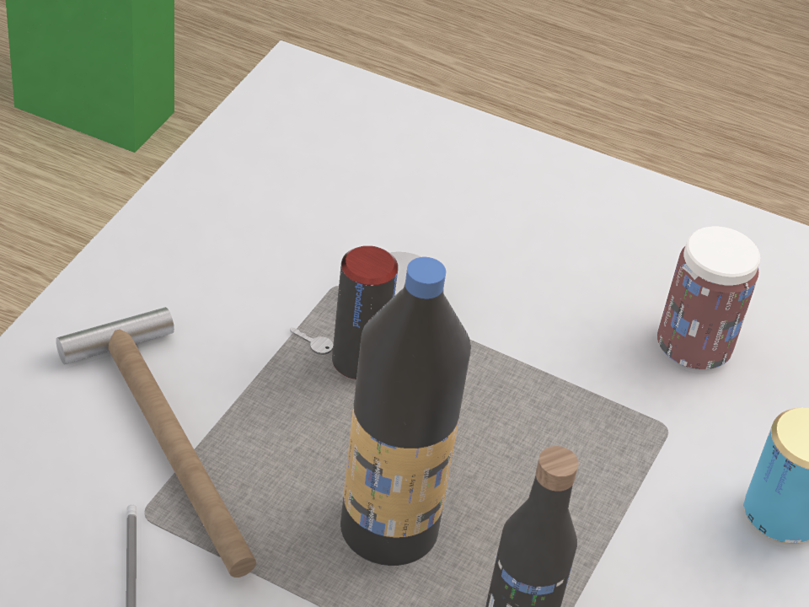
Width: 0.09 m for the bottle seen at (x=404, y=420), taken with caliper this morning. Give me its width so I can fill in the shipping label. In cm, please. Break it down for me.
True size ≈ 9.0 cm (as stated)
No estimate is needed, so the answer is 9.0 cm.
